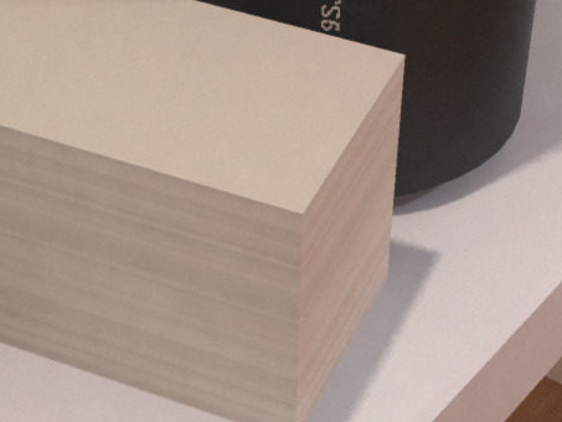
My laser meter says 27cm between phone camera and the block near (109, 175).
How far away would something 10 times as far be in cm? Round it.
270cm.

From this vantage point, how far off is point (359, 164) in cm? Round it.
Approximately 28cm.

